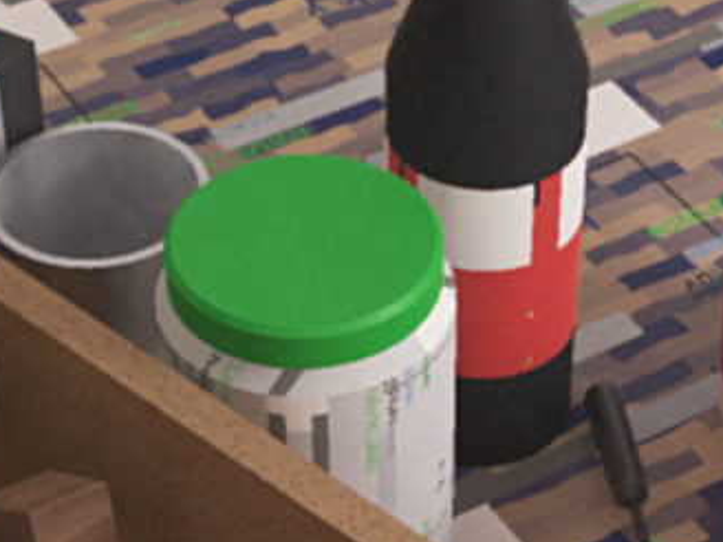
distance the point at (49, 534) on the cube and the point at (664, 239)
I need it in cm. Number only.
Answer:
31.6
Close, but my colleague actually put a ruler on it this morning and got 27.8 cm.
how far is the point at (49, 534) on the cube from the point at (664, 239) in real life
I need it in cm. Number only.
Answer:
27.8
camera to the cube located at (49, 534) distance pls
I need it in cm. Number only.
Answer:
59.2
